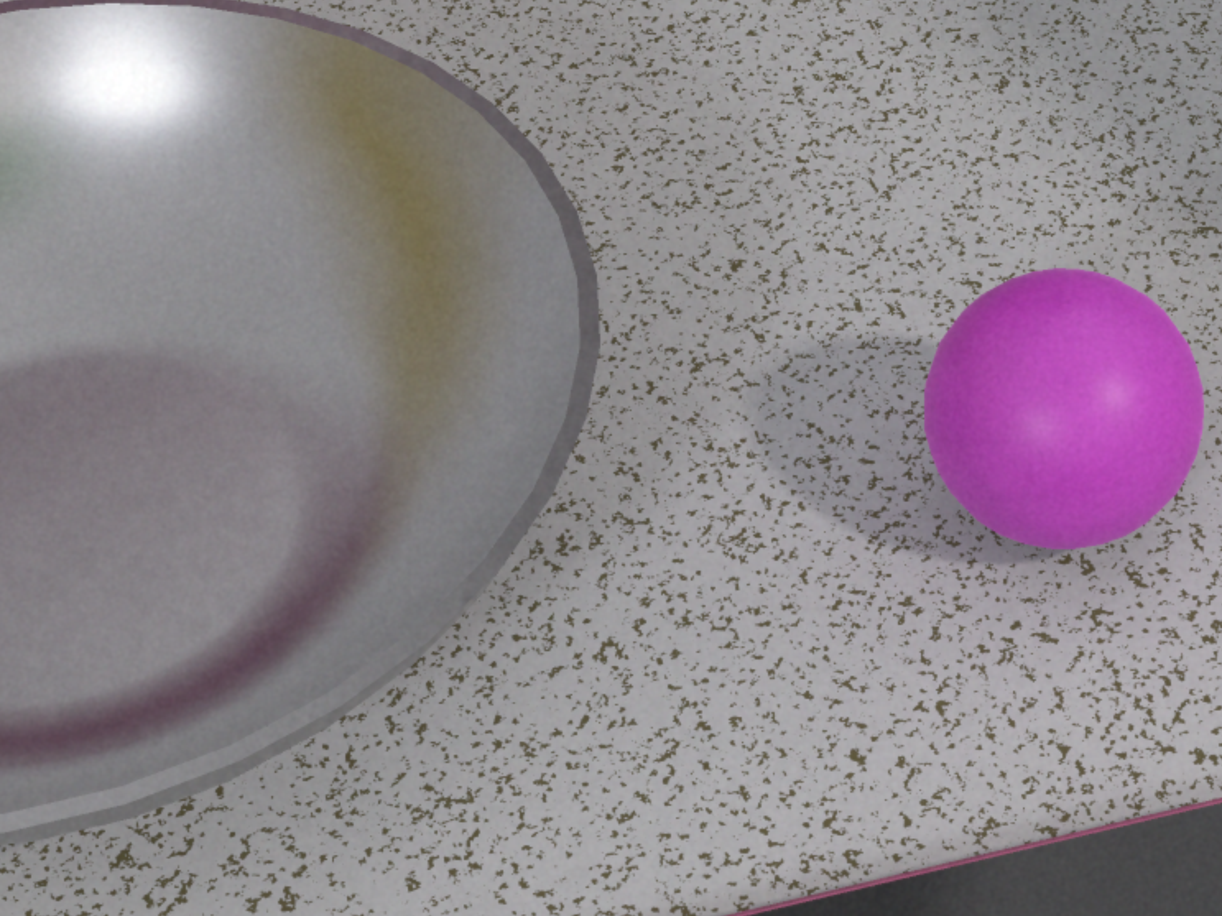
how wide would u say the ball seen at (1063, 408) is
The width across the ball seen at (1063, 408) works out to 1.6 in.
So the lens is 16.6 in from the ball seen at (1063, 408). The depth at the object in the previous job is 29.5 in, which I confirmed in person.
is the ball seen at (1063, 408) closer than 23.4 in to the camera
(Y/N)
Y
